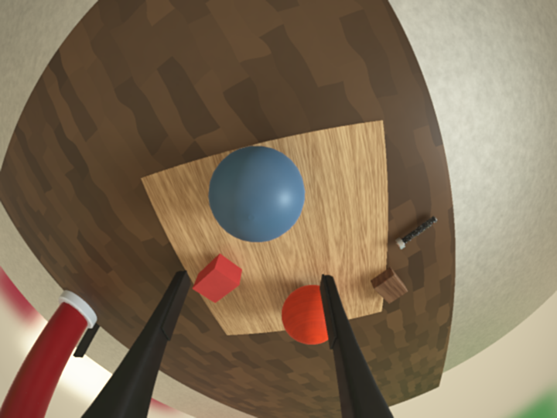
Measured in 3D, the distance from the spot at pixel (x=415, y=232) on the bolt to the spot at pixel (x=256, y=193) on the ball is 7 inches.
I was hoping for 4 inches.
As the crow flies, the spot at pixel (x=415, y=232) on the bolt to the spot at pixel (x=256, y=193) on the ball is 7 inches.
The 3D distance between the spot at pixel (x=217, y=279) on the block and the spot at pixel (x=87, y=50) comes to 11 inches.
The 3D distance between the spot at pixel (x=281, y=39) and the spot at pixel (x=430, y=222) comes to 9 inches.
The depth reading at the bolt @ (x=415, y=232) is 9 inches.
